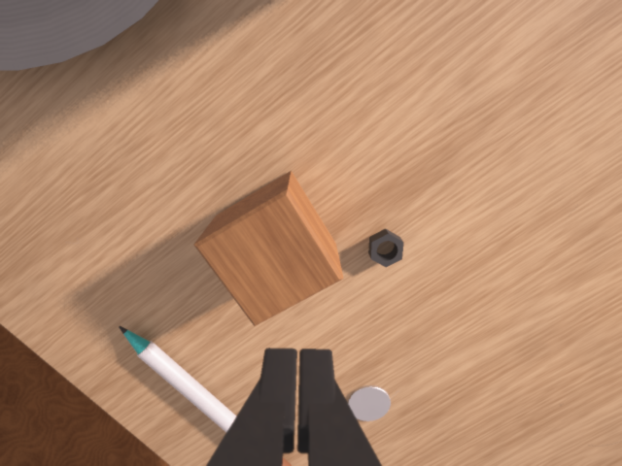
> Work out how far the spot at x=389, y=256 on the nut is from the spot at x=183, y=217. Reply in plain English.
Approximately 10.7 centimeters.
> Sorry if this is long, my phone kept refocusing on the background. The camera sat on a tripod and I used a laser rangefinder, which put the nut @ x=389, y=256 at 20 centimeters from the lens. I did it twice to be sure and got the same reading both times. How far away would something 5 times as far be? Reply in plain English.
That comes to 100 centimeters.
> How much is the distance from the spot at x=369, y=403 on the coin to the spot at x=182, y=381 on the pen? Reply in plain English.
It comes to 11 centimeters.
